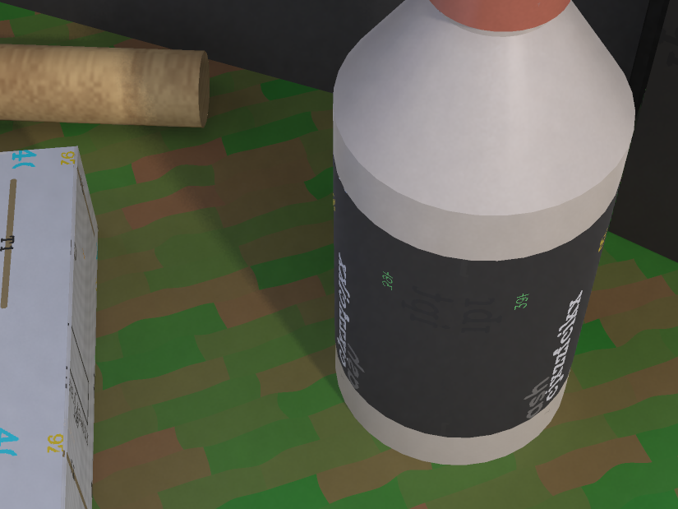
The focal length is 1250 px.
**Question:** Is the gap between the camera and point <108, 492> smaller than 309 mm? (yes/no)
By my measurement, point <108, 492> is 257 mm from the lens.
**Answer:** Yes.

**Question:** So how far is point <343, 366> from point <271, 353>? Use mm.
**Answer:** 24 mm.

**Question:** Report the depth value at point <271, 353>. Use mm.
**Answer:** 278 mm.

